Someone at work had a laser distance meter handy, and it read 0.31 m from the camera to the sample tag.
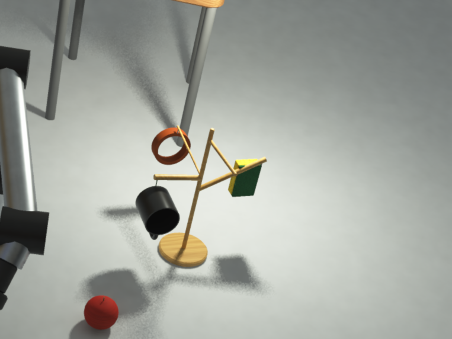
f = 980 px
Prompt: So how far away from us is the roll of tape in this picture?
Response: 2.38 m

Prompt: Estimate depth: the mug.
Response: 2.3 m

